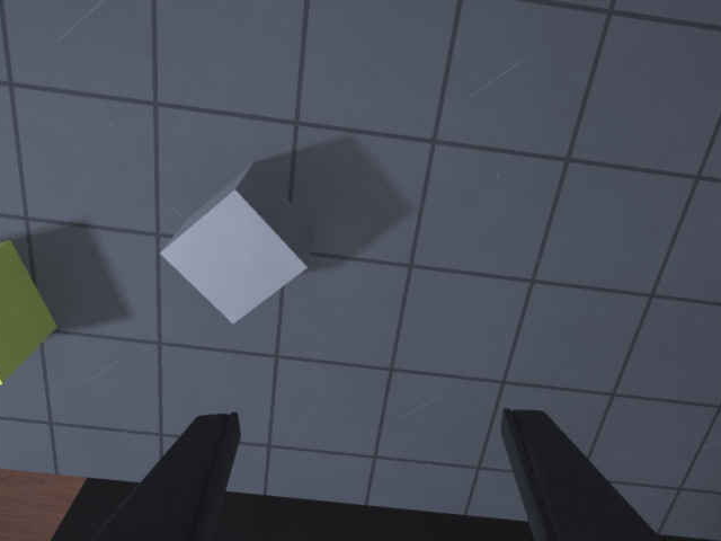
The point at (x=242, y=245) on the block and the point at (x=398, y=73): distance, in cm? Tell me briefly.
approx 9.4 cm
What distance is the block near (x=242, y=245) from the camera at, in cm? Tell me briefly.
Close to 22.1 cm.
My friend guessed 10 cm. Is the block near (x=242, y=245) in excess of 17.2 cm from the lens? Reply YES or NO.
YES
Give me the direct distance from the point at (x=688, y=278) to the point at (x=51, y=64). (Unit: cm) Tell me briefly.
Approximately 29.6 cm.
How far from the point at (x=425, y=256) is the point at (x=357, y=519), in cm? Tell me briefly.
Estimated: 58.8 cm.
